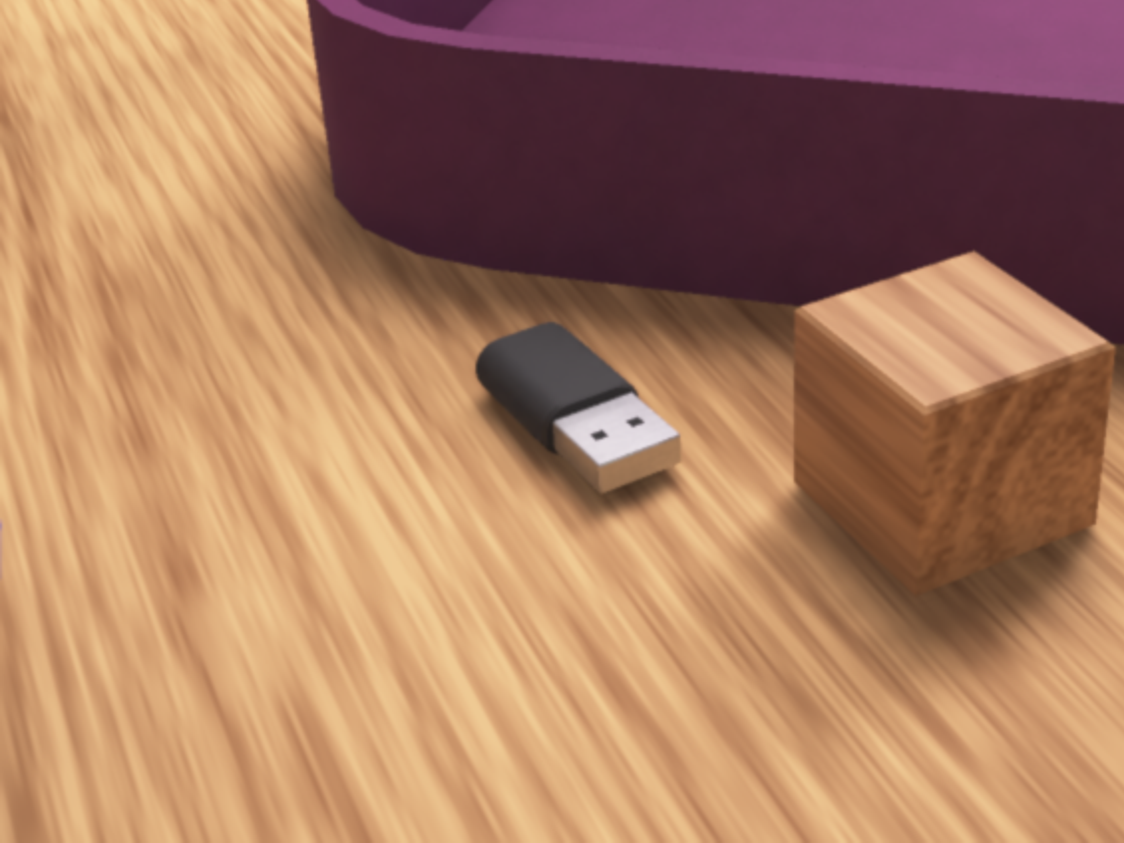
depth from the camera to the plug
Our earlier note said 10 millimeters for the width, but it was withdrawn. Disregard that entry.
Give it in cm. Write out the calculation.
Actual size ≈ 1.3 cm
Opposite edges: (542, 444), (614, 373)
Size in the image = √((614 - 542)² + (444 - 373)²) = 101 px
Focal length ≈ 1870 px
Depth = focal length × actual size / size in the image = 1870 × 1.3 / 101 = 24.1 cm
